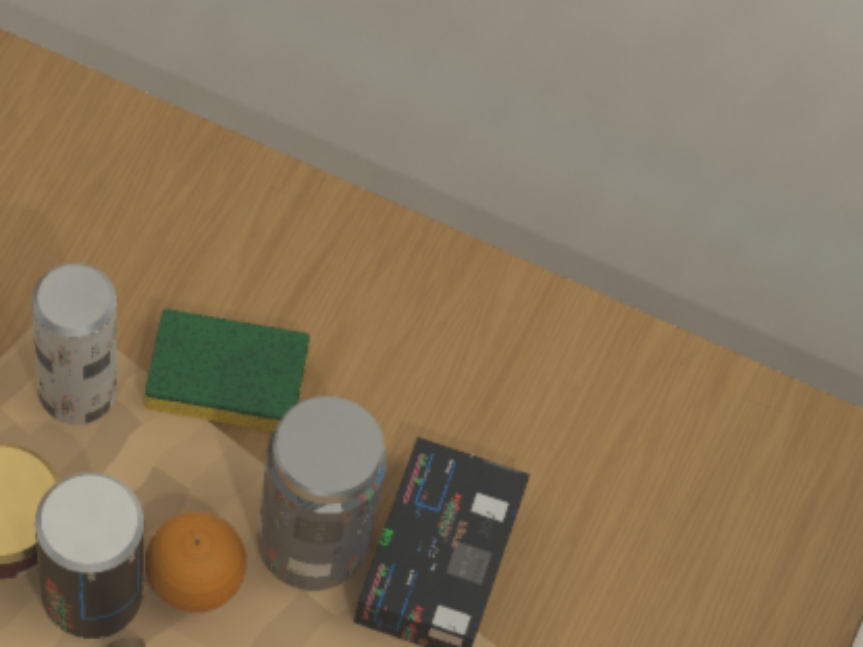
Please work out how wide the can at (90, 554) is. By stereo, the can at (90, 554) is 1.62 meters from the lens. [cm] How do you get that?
Distance from the camera ≈ 162.0 cm (as stated)
Edges: (38, 555), (142, 555)
Span in pixels = 142 - 38 = 104 px
Focal length ≈ 2430 px
Real span = distance from the camera · span in pixels / focal length = 162.0 · 104 / 2430 = 6.9 cm
